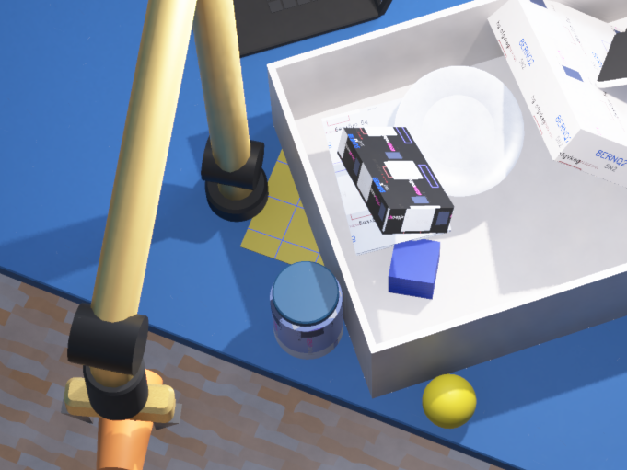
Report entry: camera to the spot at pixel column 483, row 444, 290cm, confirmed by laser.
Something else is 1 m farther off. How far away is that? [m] 3.9 m
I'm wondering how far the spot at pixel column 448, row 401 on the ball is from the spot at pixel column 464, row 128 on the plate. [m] Approximately 0.35 m
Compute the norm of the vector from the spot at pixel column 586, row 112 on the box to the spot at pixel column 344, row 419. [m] Approximately 0.95 m
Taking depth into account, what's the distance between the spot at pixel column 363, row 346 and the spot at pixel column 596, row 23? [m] Approximately 0.55 m
